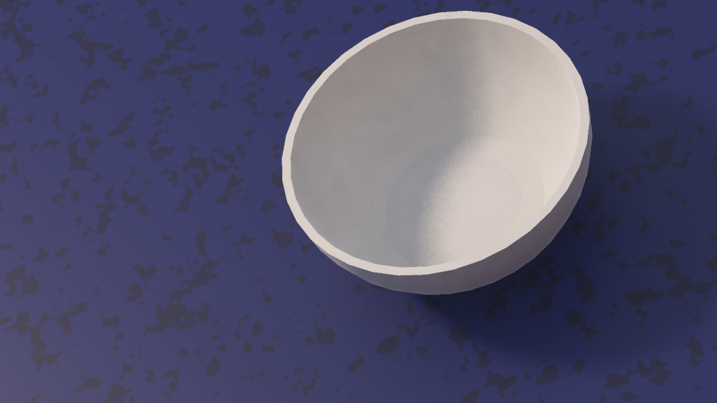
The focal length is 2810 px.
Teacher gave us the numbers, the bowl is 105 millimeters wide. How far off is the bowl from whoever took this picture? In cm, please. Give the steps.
Real span ≈ 10.5 cm (given)
Endpoints: (328, 257), (558, 45)
Apparent span = √((558 - 328)² + (257 - 45)²) = 313 px
Depth = focal length · real span / apparent span = 2810 · 10.5 / 313 = 94.3 cm
